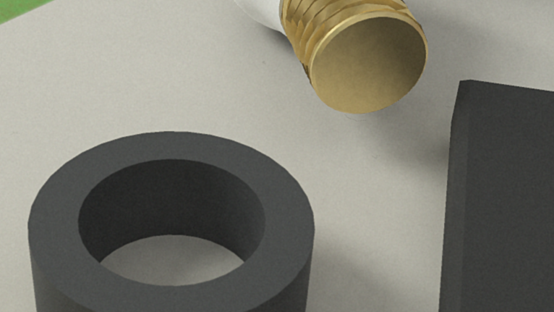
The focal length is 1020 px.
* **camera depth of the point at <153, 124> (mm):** 225
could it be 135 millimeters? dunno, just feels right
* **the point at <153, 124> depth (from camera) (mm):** 225
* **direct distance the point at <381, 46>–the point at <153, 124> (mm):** 54
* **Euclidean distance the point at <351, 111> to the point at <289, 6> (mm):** 27
